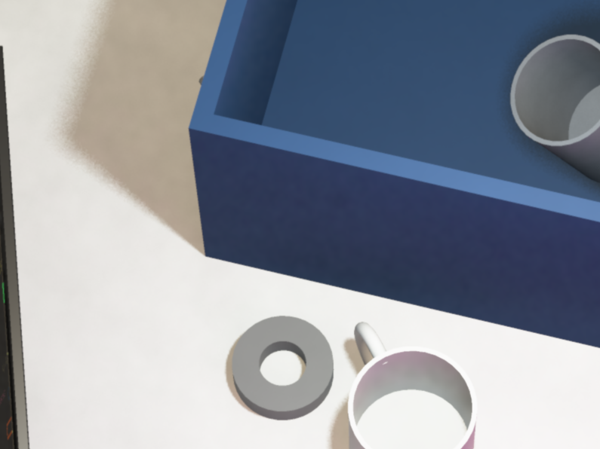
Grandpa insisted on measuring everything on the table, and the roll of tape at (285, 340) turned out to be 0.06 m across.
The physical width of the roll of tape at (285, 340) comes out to 0.06 m.
